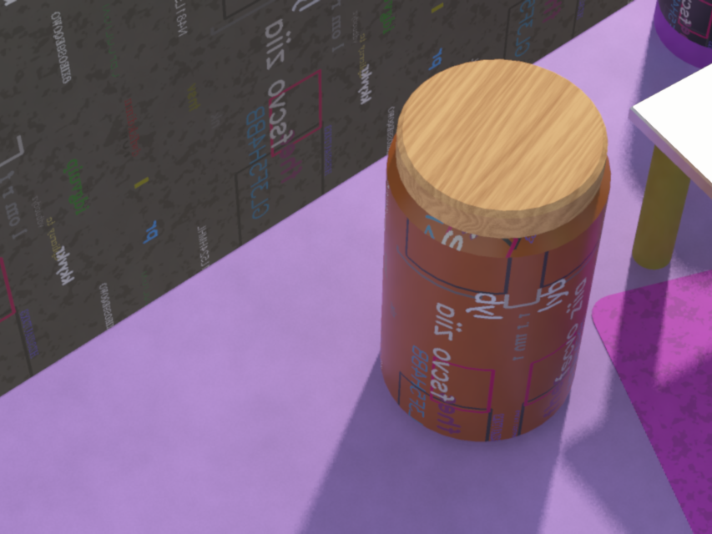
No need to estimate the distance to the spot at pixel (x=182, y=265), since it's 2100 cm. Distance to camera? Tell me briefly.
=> 2100 cm can't be right. It looks like about 113.8 cm.
